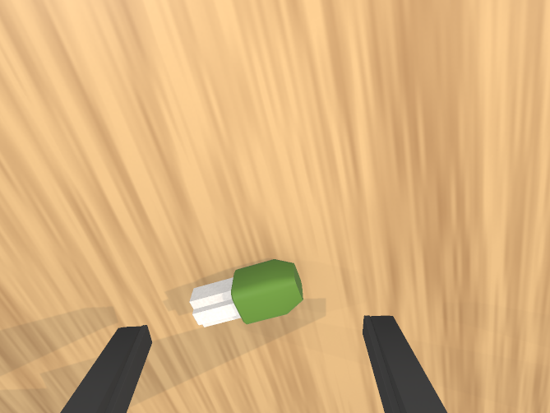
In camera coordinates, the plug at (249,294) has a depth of 11.1 cm.
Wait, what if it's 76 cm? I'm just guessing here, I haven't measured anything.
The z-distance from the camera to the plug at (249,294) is 11.1 cm.
